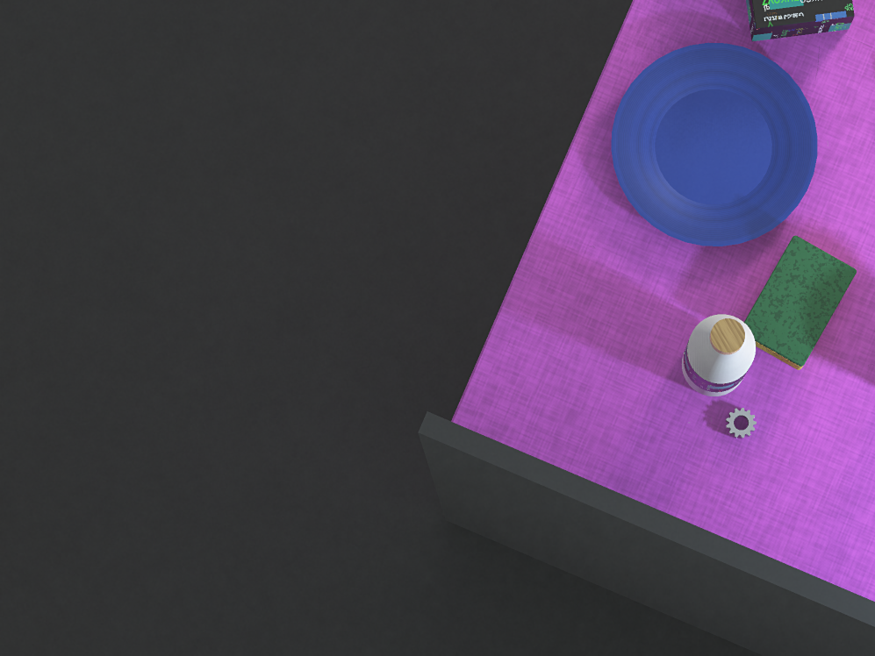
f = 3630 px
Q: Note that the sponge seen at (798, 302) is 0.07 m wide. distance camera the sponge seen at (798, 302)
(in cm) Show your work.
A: True span = 7.0 cm, as given
Opposite edges: (765, 284), (828, 320)
Span in the image = √((828 − 765)² + (320 − 284)²) = 73 px
Depth = focal length × true span ÷ span in the image = 3630 × 7.0 ÷ 73 = 348.1 cm
